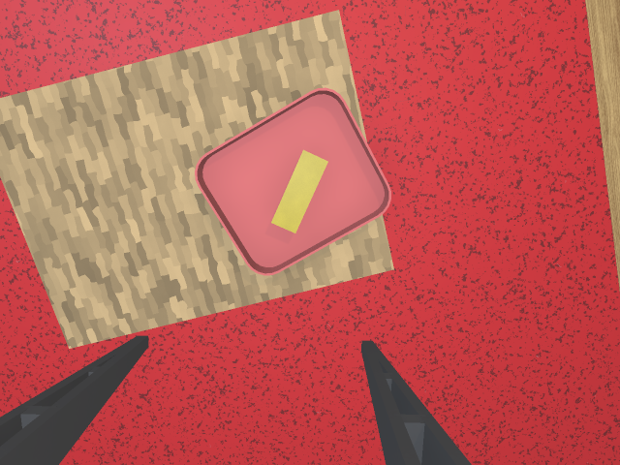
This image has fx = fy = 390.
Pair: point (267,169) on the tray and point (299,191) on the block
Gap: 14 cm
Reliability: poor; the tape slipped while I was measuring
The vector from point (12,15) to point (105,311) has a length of 32.8 cm.
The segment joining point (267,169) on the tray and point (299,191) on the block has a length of 4.9 cm.
